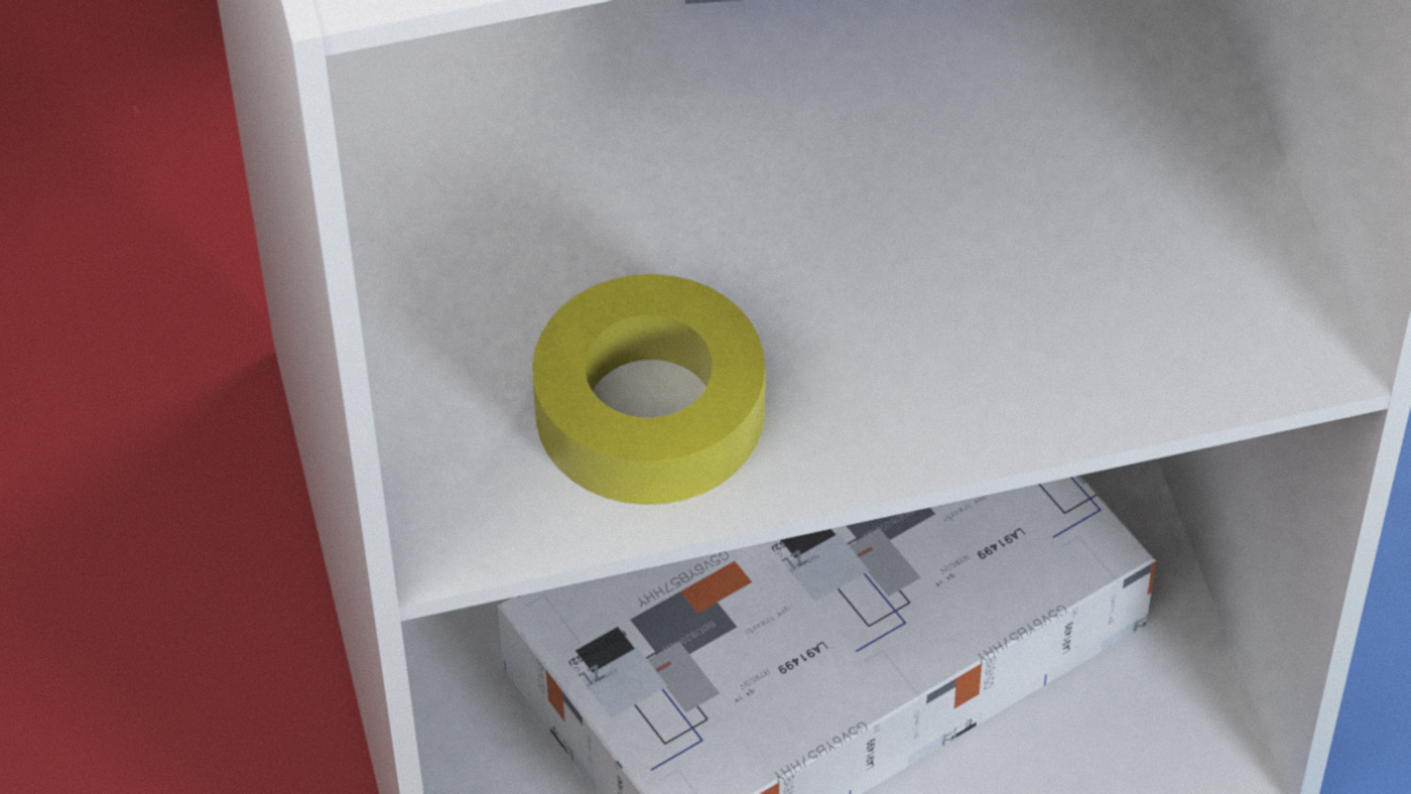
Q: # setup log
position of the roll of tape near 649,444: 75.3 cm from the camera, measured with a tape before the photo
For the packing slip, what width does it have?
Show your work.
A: Depth ≈ 75.3 cm (as stated)
Edges: (533, 389), (764, 389)
Size in pixels = 764 - 533 = 231 px
Focal length ≈ 3880 px
Actual size = depth × size in pixels / focal length = 75.3 × 231 / 3880 = 4.5 cm
